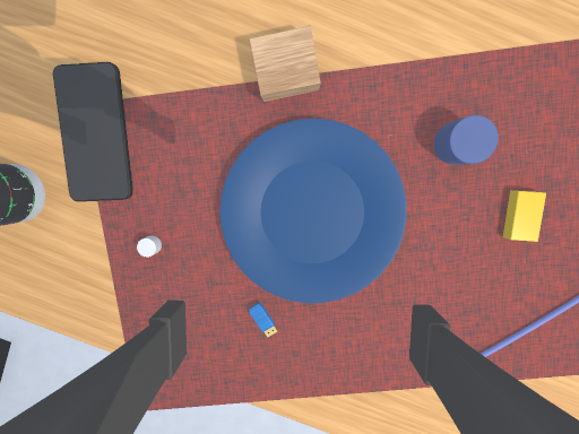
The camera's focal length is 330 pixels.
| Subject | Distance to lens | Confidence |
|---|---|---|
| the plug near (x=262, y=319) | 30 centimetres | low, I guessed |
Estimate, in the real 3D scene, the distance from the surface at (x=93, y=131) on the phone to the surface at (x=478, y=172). 43.1 centimetres
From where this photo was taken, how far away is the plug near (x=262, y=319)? 38.6 centimetres
